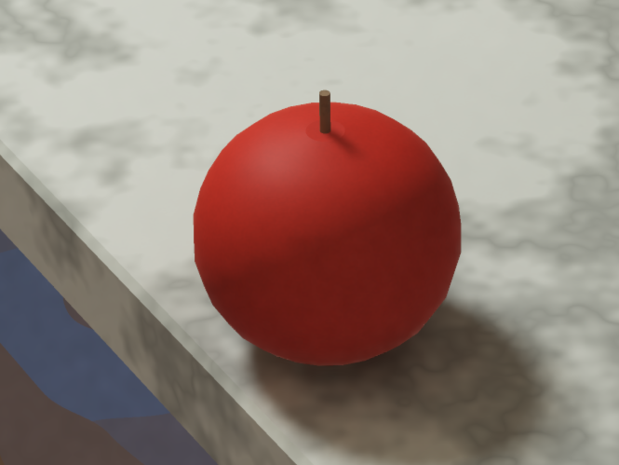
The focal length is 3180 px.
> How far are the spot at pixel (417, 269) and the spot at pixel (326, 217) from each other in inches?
Around 1 inch, point to point.
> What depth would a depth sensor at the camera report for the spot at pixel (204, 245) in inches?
I'd estimate 28.4 inches.
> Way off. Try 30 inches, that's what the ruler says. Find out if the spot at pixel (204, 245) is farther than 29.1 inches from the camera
yep
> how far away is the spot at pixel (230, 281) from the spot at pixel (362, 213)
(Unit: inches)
It comes to 1.4 inches.
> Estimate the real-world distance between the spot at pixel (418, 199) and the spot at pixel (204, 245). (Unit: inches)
Straight line: 2.1 inches.
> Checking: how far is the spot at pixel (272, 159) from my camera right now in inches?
It's 29.7 inches away.
